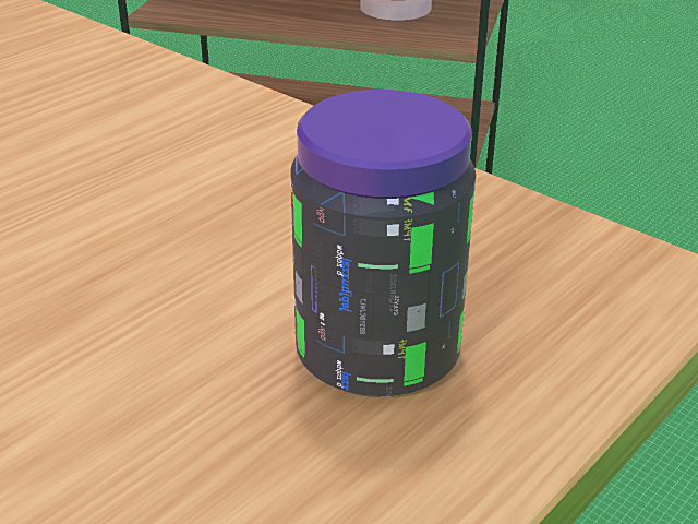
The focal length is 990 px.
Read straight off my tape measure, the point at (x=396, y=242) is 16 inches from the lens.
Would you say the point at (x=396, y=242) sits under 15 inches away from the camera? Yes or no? no
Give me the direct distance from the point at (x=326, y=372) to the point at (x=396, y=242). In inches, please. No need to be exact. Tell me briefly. The 3D distance between the point at (x=326, y=372) and the point at (x=396, y=242) comes to 3 inches.
